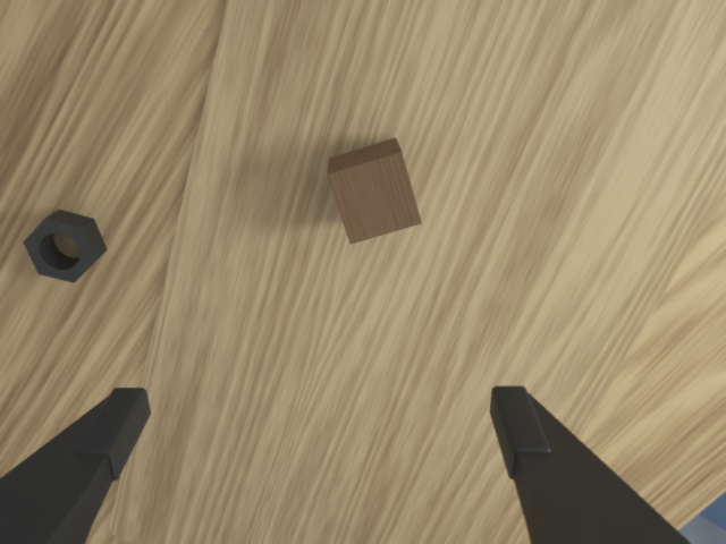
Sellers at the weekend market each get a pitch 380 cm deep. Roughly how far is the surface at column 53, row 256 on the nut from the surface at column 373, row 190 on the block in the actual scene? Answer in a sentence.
The distance from the surface at column 53, row 256 on the nut to the surface at column 373, row 190 on the block is 21 cm.
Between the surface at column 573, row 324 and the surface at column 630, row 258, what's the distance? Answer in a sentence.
The Euclidean distance from the surface at column 573, row 324 to the surface at column 630, row 258 measures 6 cm.
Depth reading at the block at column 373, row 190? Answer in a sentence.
The camera depth at the block at column 373, row 190 is 34 cm.
